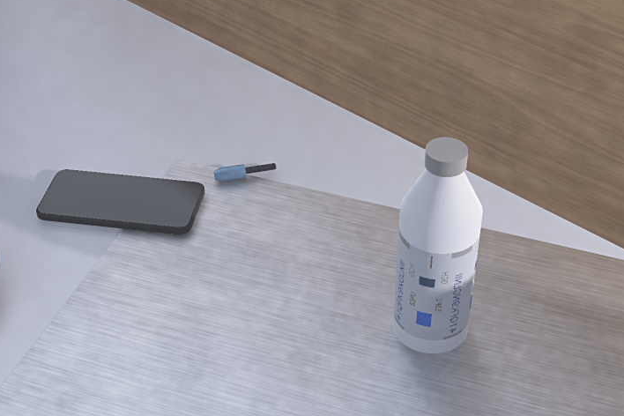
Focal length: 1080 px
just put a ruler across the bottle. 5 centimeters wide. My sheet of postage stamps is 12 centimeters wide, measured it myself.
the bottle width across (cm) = 5
